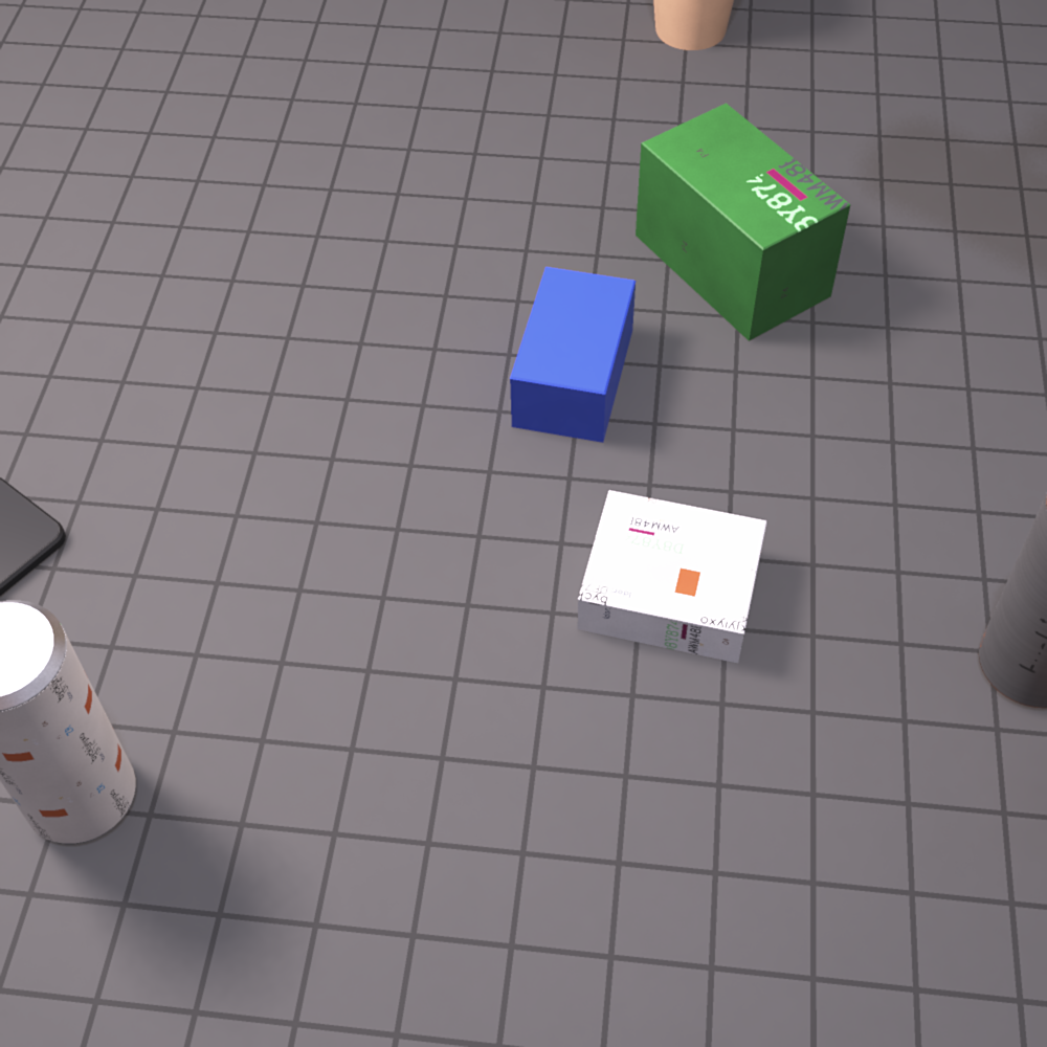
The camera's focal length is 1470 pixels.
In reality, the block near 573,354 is 5.7 cm wide.
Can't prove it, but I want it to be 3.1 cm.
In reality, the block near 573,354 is 5.7 cm wide.
